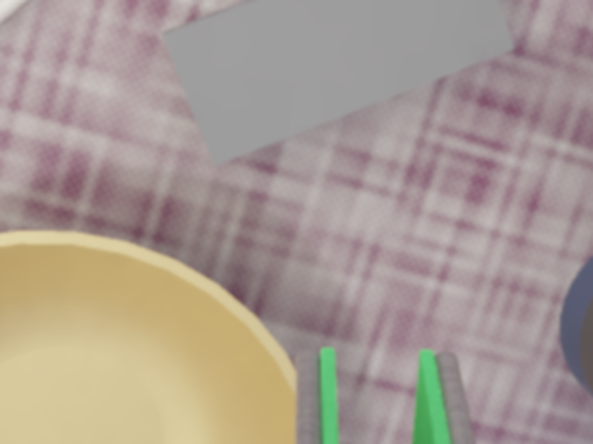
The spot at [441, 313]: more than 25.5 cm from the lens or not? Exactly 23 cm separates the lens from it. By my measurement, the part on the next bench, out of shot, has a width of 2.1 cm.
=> no
